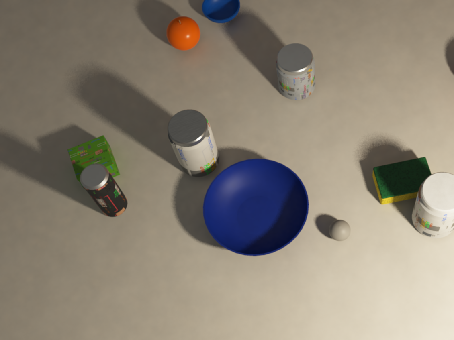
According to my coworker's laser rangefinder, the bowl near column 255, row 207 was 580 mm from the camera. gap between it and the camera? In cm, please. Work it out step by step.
Distance from the camera = 58.0 cm (as stated)
Answer: 58.0 cm
